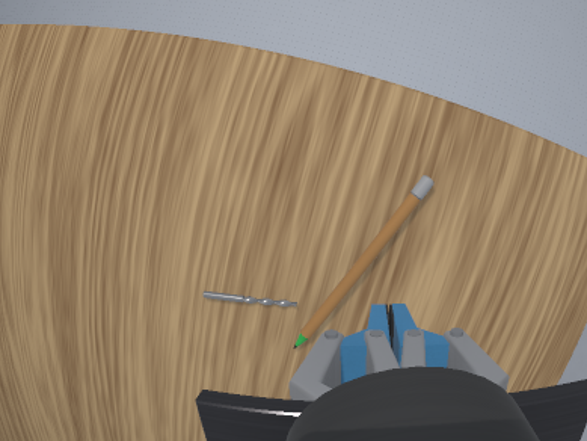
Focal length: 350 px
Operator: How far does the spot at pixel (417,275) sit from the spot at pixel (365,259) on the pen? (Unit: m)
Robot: Approx. 0.038 m
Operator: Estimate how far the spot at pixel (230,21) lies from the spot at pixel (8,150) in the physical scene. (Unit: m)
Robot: Approx. 1.064 m
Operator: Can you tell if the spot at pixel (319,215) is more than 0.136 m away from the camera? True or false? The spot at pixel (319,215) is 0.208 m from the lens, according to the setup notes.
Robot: True
